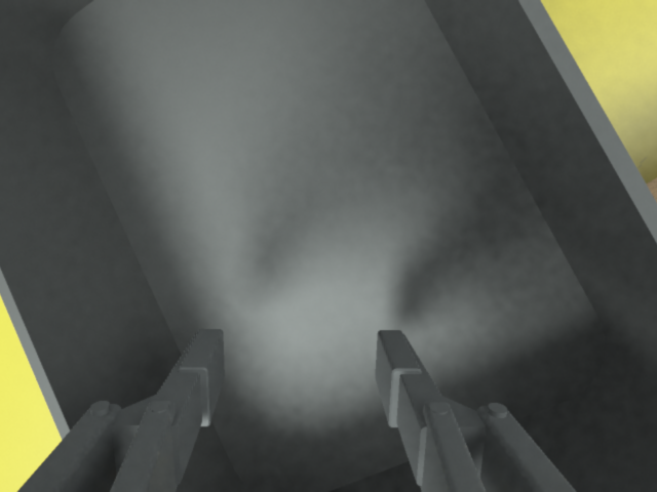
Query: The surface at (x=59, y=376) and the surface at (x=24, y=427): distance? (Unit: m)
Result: around 0.127 m
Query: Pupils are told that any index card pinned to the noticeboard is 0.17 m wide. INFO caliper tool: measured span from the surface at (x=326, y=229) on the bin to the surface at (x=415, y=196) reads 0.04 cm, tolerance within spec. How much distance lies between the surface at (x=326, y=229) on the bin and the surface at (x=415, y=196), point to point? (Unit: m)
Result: I think there's been a mix-up: it looks like 0.04 m, not 0.04 cm.
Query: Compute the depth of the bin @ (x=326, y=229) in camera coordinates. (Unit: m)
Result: around 0.199 m
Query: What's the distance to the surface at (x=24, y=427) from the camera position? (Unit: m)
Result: around 0.233 m
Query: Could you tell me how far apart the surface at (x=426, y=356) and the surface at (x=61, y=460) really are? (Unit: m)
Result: around 0.138 m
